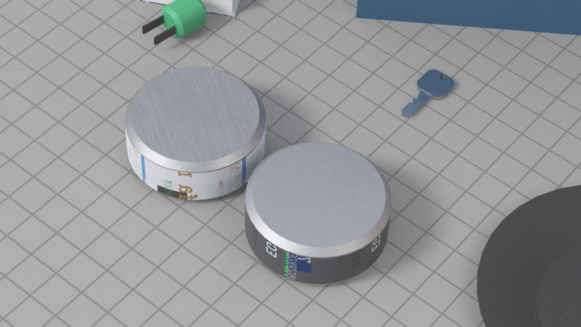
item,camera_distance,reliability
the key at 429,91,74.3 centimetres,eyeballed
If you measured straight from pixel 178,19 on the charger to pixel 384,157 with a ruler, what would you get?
It's about 16.5 centimetres.

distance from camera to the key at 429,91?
About 89.9 centimetres.

